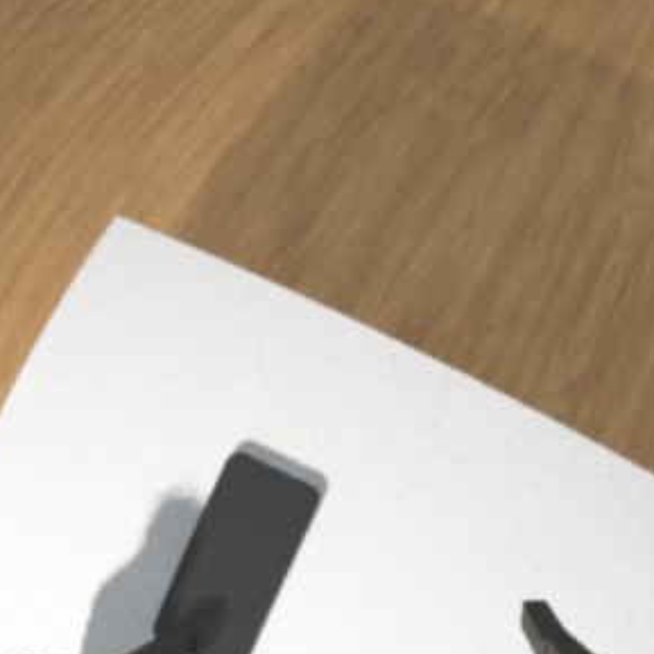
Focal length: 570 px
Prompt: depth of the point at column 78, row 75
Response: 152.4 cm.

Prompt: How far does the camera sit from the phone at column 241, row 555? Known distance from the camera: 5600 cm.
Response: Roughly 35.6 cm. The 5600 cm figure must have the wrong number or unit.

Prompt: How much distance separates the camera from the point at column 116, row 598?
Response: 36.3 cm.

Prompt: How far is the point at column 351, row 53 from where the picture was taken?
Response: 140 cm.

